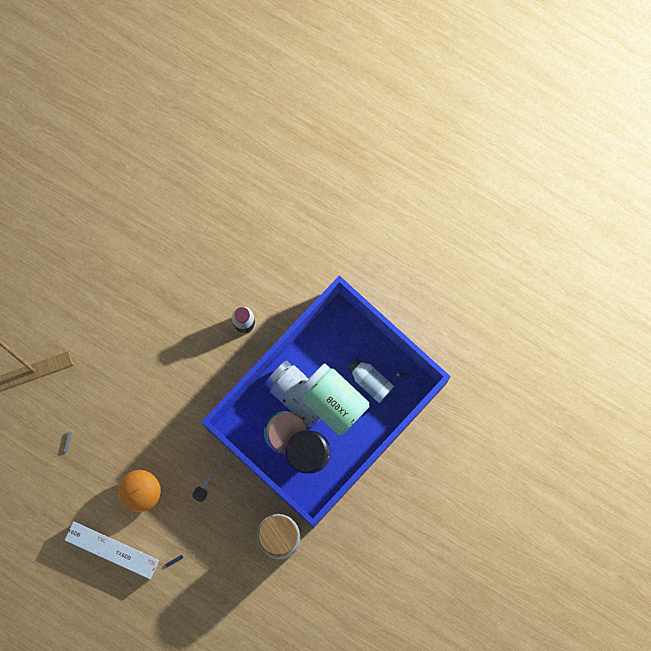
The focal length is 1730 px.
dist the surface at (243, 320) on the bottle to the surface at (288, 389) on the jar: 16 cm
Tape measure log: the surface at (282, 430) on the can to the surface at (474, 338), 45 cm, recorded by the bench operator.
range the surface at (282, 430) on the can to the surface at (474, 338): 45 cm
